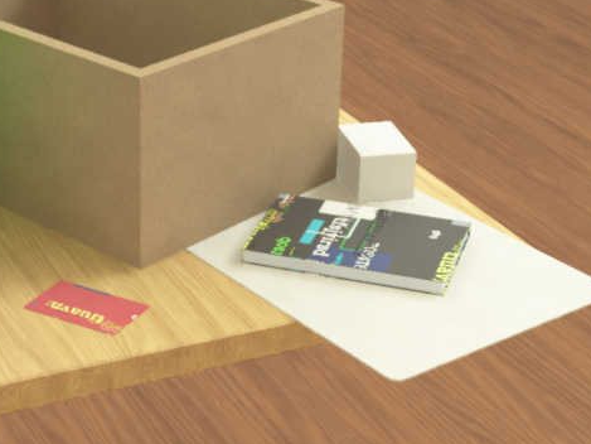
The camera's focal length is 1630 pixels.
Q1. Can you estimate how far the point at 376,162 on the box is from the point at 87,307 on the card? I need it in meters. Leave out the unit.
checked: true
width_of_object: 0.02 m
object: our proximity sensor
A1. 0.32

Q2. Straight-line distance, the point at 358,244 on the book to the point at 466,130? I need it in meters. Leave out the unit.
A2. 2.24

